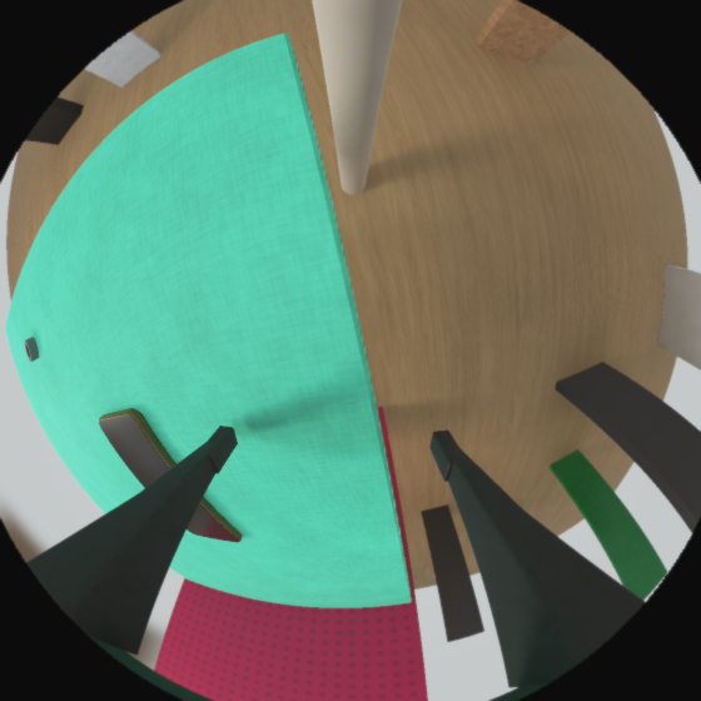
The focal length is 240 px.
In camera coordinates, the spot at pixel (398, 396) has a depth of 106.2 centimeters.
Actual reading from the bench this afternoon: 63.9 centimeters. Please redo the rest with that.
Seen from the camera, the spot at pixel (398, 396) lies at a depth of 63.9 centimeters.
